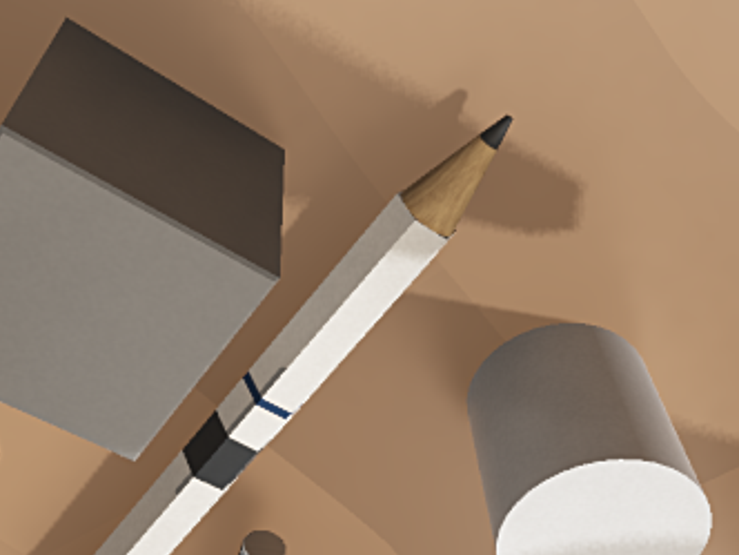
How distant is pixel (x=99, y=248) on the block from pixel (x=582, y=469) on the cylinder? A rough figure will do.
Roughly 7 cm in a straight line.

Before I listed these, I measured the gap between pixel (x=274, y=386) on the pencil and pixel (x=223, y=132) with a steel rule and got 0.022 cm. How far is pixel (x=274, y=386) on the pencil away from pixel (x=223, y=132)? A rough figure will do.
It looks closer to 4 cm, so I'd double-check that 0.022 cm.

